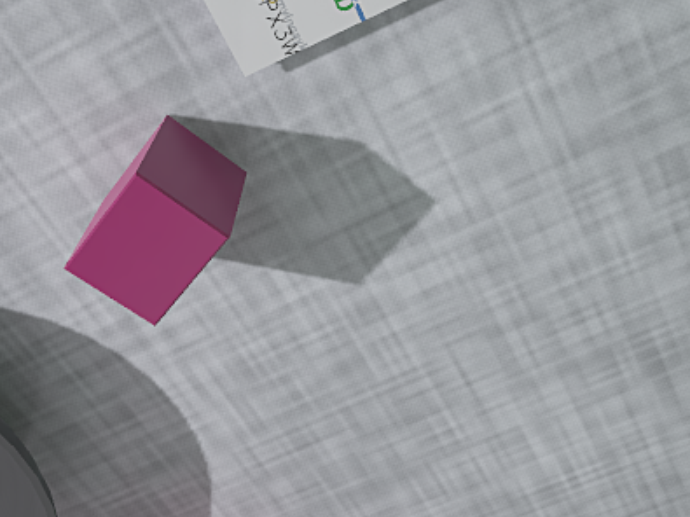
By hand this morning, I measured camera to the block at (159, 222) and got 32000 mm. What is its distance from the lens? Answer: I think there's been a mix-up: it looks like 243 mm, not 32000 mm.
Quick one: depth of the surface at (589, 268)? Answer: 304 mm
